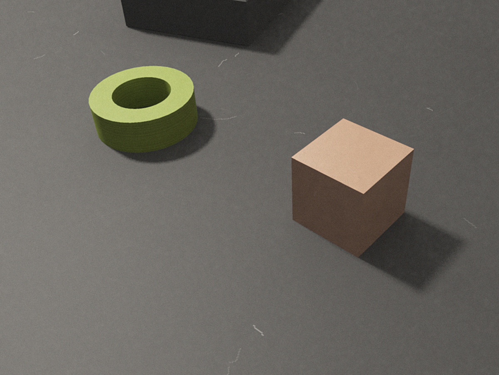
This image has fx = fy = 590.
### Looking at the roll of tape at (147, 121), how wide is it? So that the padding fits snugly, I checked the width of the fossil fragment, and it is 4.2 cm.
5.4 cm

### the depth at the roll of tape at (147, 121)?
29.8 cm

